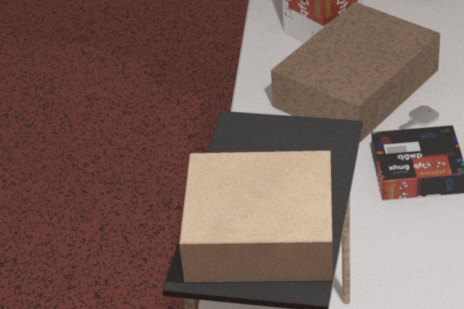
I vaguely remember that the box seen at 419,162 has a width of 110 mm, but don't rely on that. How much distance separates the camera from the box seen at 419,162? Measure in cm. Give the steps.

Actual size ≈ 8.6 cm
Edges: (375, 166), (463, 158)
Size in pixels = √((463 − 375)² + (166 − 158)²) = 88 px
Focal length ≈ 1200 px
Depth = focal length × actual size ÷ size in pixels = 1200 × 8.6 ÷ 88 = 117.3 cm
